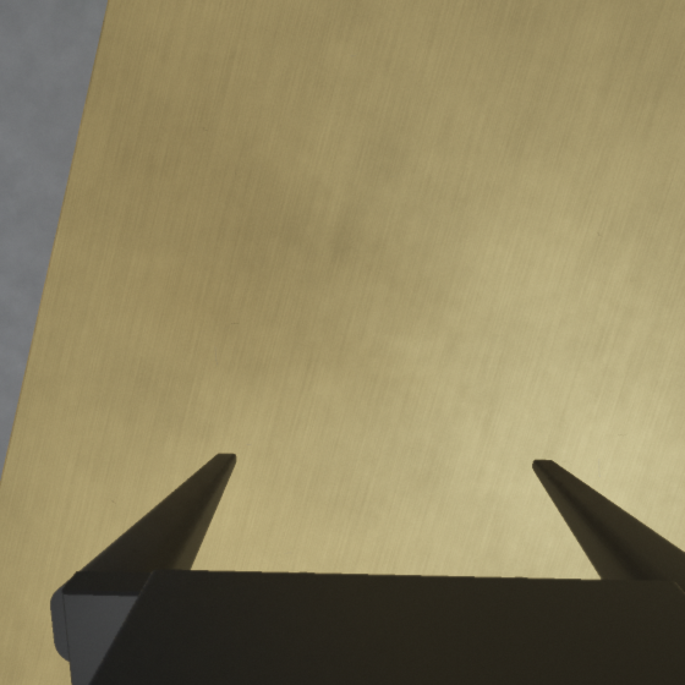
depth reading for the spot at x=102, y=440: 0.252 meters
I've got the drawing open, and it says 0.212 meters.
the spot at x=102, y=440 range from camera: 0.212 meters
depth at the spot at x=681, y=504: 0.196 meters
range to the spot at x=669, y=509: 0.196 meters
